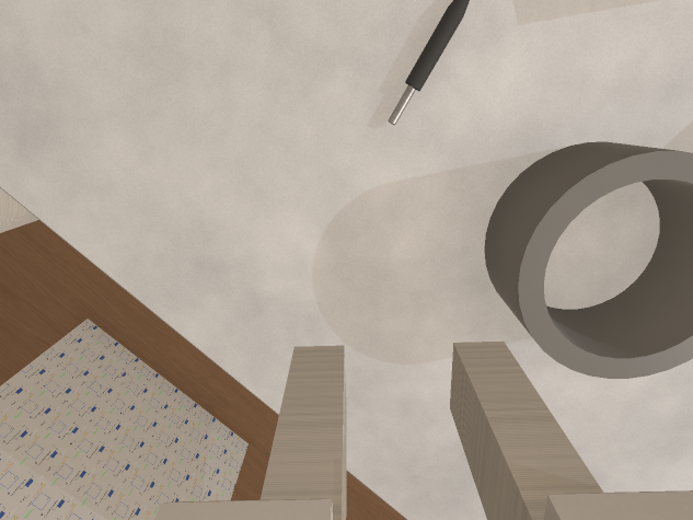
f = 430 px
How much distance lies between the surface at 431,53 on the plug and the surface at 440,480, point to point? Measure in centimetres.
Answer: 24.1
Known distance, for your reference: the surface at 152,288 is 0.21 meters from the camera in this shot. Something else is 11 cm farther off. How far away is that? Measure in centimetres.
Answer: 32
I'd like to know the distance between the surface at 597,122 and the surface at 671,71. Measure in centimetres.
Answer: 3.3
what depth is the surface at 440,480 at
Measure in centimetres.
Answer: 24.6
